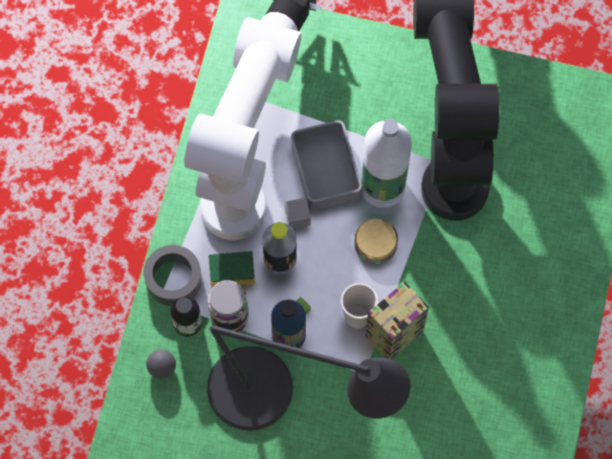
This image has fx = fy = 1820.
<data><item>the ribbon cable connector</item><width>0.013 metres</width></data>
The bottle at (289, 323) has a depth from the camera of 3.4 metres.
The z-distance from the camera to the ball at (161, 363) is 3.4 metres.
